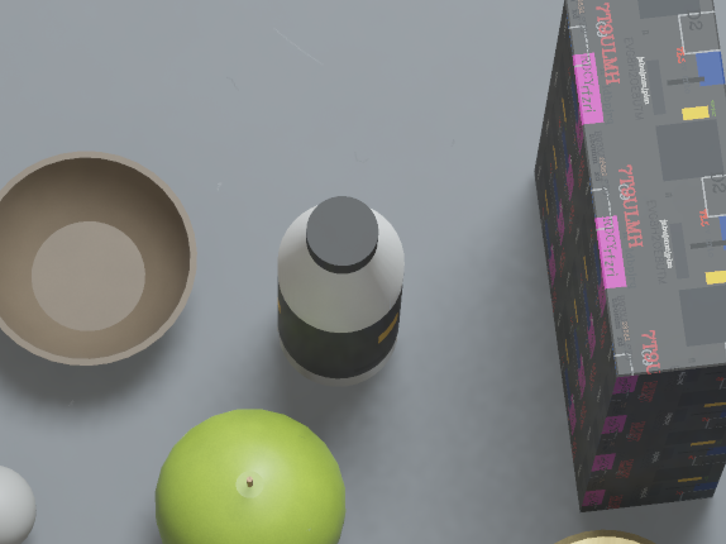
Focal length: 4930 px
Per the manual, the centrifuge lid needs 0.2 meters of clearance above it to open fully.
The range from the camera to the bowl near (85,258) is 2.2 meters.
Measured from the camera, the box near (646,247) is 1.95 meters away.
